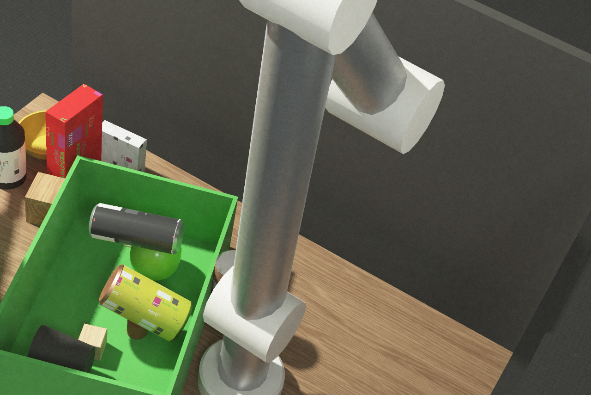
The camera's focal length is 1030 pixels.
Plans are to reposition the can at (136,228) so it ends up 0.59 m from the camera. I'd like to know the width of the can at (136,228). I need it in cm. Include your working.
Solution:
Distance from the camera ≈ 151.5 cm
Edge pixels: (132, 245), (139, 211)
Apparent size = √((139 - 132)² + (245 - 211)²) = 35 px
Physical size = distance from the camera · apparent size / focal length = 151.5 · 35 / 1030 = 5.1 cm
